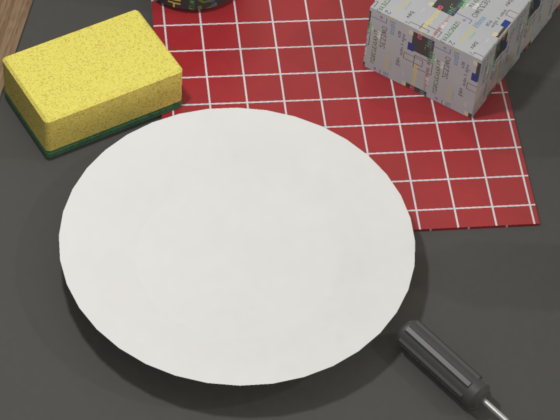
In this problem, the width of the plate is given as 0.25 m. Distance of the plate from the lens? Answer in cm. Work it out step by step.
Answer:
Physical span = 25.0 cm, as given
Edges: (59, 246), (414, 246)
Apparent span = 414 − 59 = 355 px
Focal length ≈ 2010 px
Depth = focal length × physical span ÷ apparent span = 2010 × 25.0 ÷ 355 = 141.5 cm
